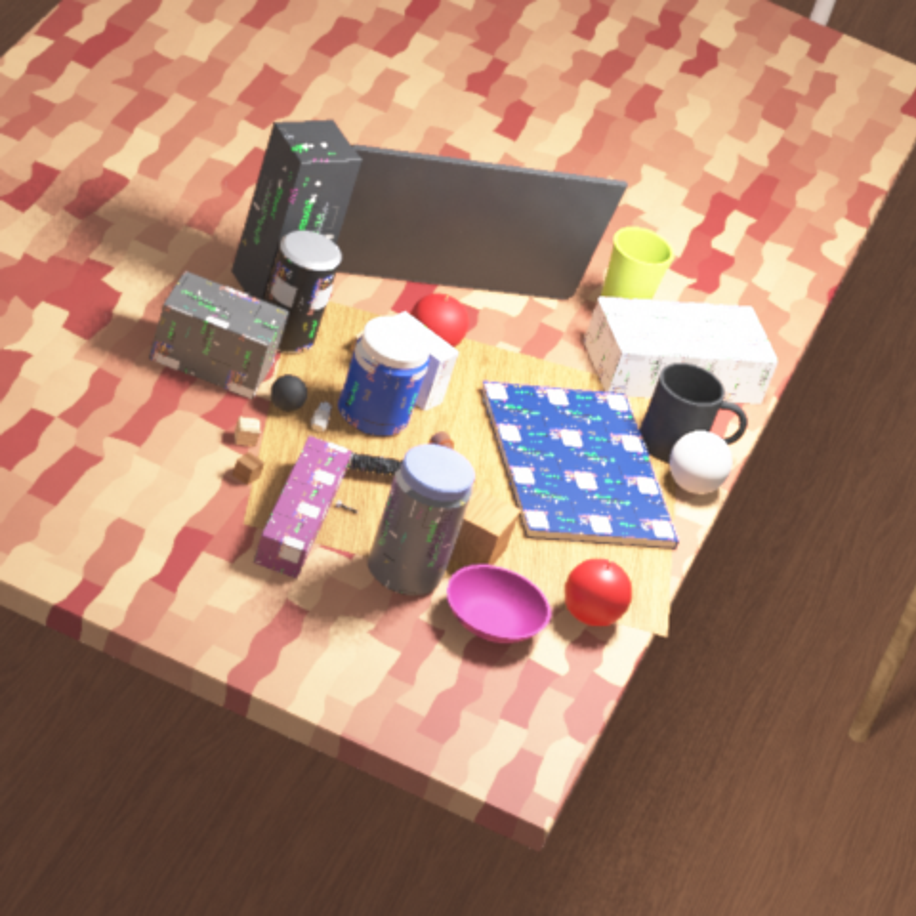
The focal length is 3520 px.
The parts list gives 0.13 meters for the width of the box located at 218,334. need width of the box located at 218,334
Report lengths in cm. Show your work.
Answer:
Real size = 13.0 cm (from the question)
Answer: 13.0 cm
